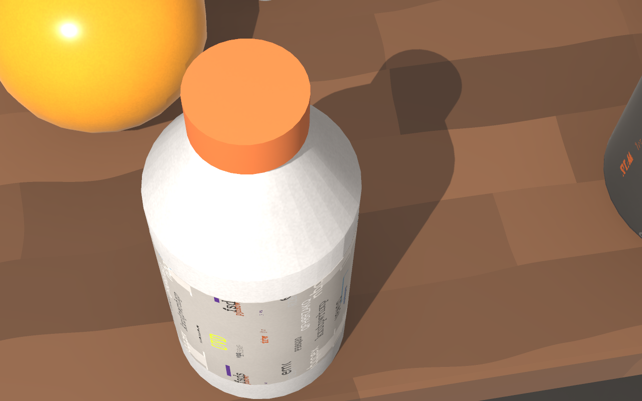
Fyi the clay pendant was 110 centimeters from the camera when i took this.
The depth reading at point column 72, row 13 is 33 centimeters.
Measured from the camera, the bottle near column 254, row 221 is 24.7 centimeters away.
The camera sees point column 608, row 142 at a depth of 38.6 centimeters.
